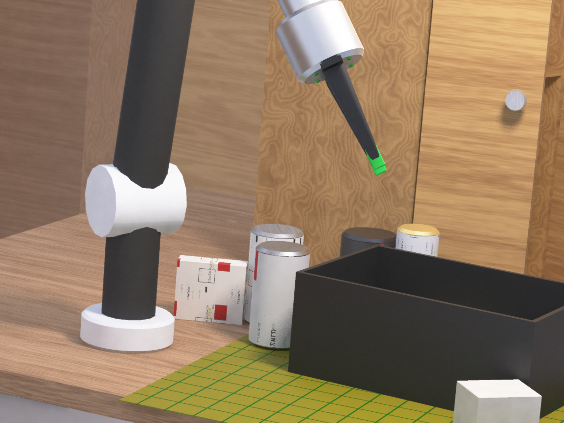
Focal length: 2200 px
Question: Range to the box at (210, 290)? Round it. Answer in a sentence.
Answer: It's 2.7 m away.

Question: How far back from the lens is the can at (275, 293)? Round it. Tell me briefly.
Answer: Close to 2.6 m.

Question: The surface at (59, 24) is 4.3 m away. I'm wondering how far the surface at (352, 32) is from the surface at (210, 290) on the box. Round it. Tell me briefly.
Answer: 0.7 m

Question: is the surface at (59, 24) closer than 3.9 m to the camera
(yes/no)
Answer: No

